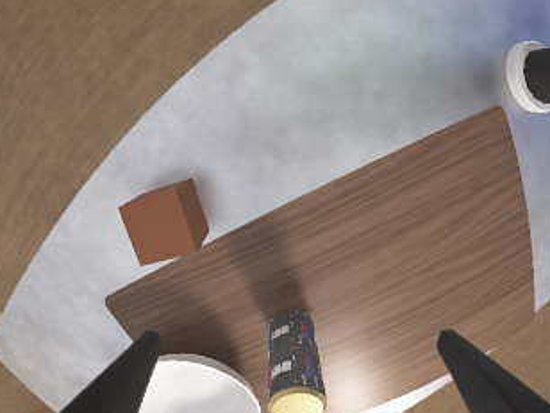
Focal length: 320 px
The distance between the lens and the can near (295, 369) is 25.7 centimeters.
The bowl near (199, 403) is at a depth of 39.9 centimeters.
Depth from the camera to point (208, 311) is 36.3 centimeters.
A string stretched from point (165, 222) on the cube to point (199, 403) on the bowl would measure 30.3 centimeters.
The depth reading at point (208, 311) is 36.3 centimeters.
